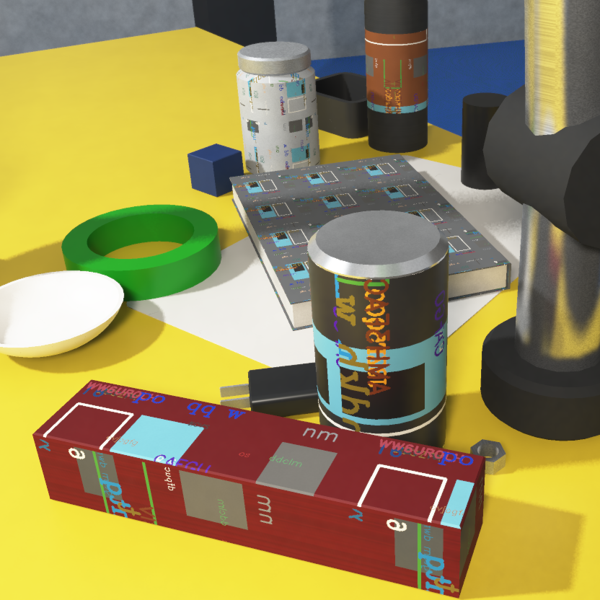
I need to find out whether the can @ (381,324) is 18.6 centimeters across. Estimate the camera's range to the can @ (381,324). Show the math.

True size ~ 6.3 cm
Edges: (313, 327), (447, 330)
Apparent size = sqrt((447 - 313)**2 + (330 - 327)**2) = 134 px
Focal length ~ 860 px
Distance = focal length * true size / apparent size = 860 * 6.3 / 134 = 40.4 cm
